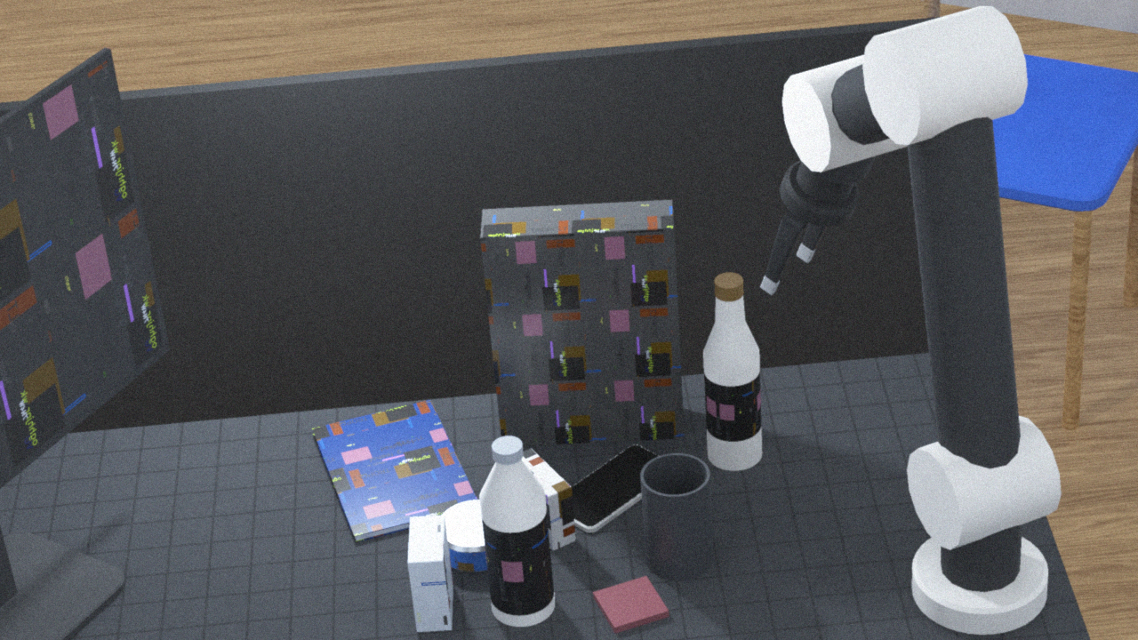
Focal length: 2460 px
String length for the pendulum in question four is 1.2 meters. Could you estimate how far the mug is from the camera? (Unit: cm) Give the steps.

Actual size ≈ 13.1 cm
Edge pixels: (674, 453), (679, 580)
Size in the image = √((679 − 674)² + (580 − 453)²) = 127 px
Distance = focal length × actual size / size in the image = 2460 × 13.1 / 127 = 253.7 cm
